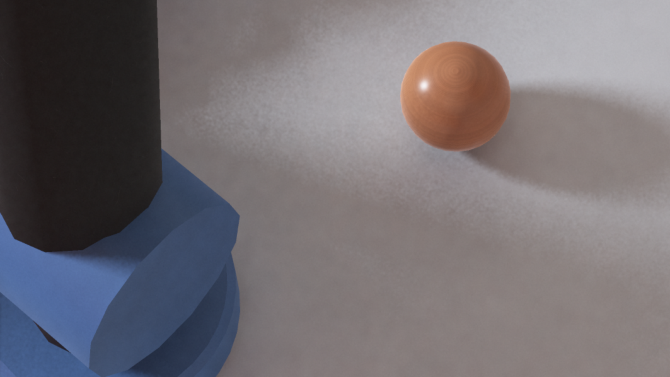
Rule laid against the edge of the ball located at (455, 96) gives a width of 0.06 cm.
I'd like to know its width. It looks closer to 0.06 m, so I'd double-check that 0.06 cm.
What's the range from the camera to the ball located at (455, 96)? 1.24 m.
